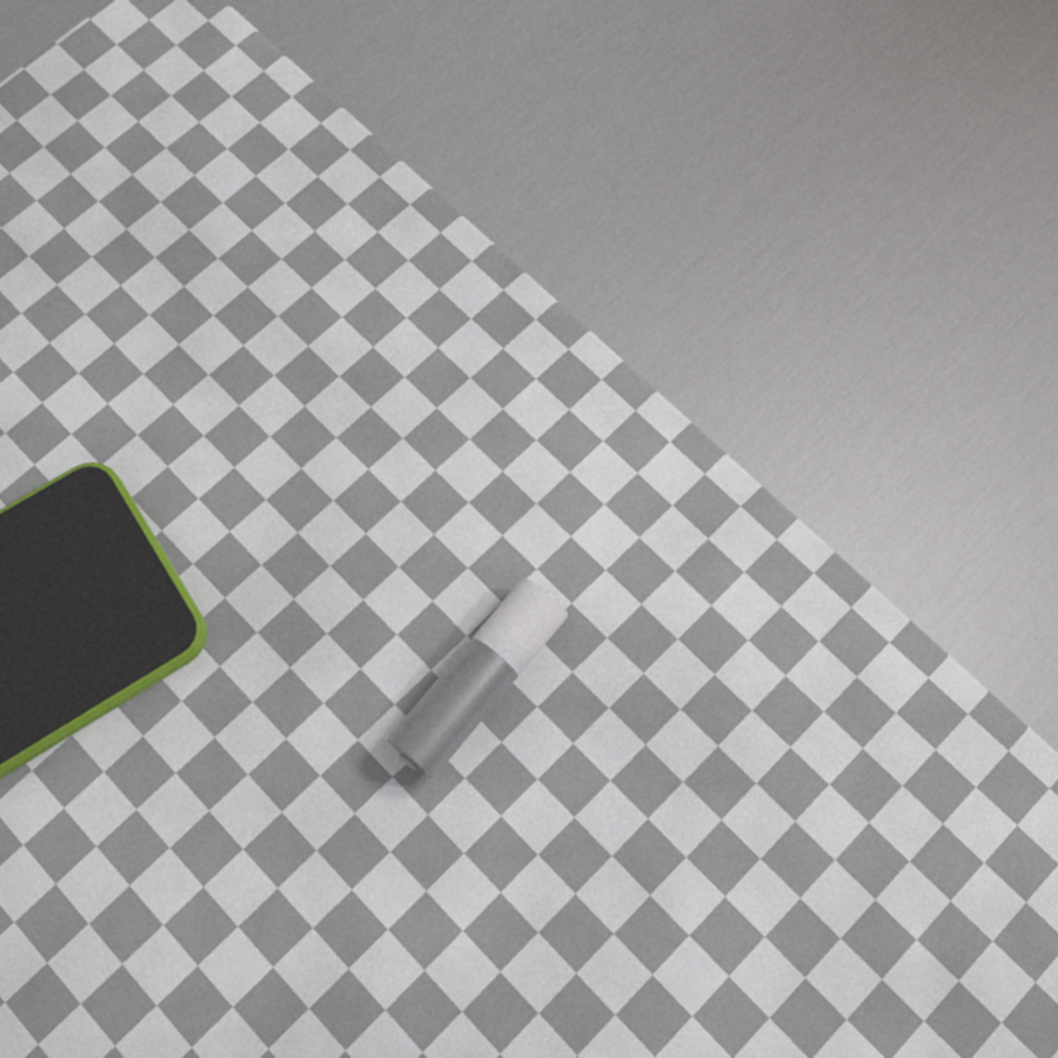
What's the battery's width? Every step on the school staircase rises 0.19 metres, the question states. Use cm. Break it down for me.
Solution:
Distance from the camera: about 36.0 cm
Edges: (455, 659), (500, 696)
Size in the image = sqrt((500 - 455)^2 + (696 - 659)^2) = 58 px
Focal length: about 1210 px
Real size = distance from the camera * size in the image / focal length = 36.0 * 58 / 1210 = 1.7 cm
